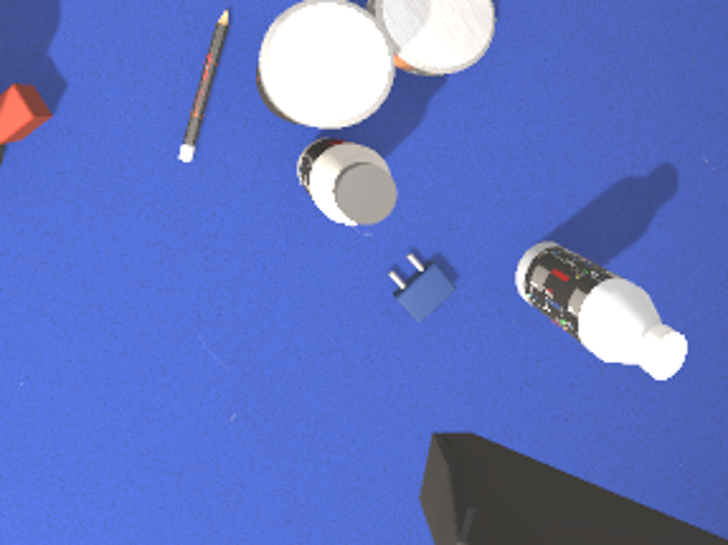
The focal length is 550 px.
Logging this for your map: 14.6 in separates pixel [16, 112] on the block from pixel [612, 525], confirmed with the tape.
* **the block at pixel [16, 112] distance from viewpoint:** 11.6 in.
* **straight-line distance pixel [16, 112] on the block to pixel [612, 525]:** 14.6 in.
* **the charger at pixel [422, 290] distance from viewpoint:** 16.3 in.
